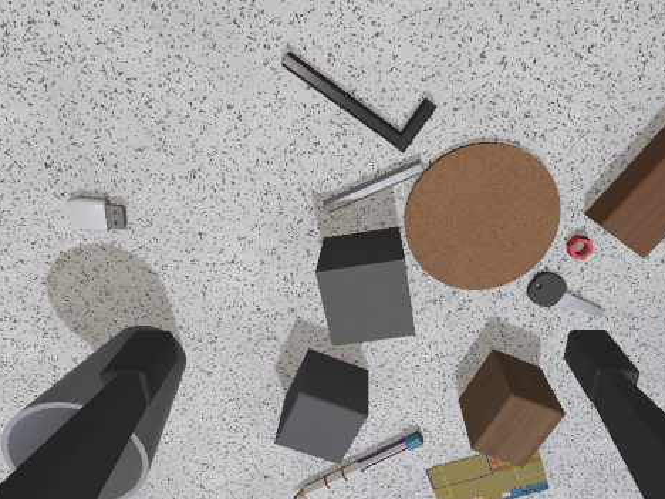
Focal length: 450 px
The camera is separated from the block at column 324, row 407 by 27 cm.
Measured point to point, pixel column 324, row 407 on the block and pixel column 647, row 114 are 24 cm apart.
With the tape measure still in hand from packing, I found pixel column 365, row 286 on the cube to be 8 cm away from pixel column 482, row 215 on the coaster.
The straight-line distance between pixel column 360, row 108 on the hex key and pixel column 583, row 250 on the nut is 15 cm.
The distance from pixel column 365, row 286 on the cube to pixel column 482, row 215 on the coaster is 8 cm.
